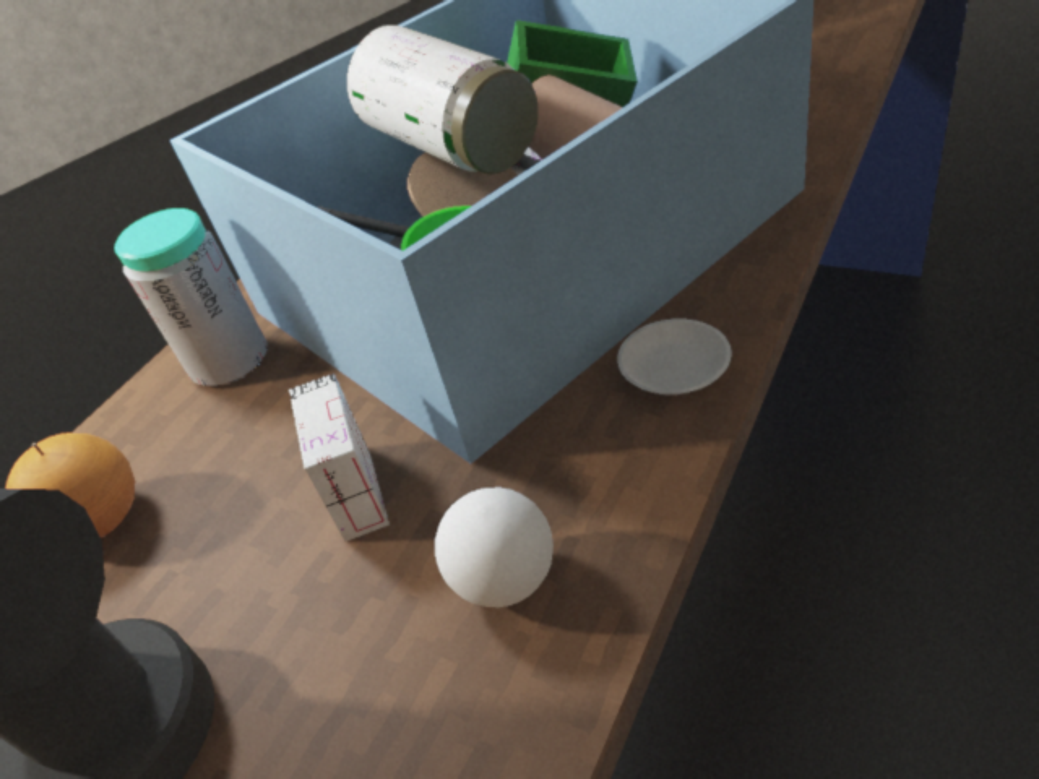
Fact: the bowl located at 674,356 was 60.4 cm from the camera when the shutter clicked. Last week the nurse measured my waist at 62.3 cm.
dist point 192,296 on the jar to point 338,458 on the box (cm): 21.8
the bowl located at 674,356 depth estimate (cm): 60.4
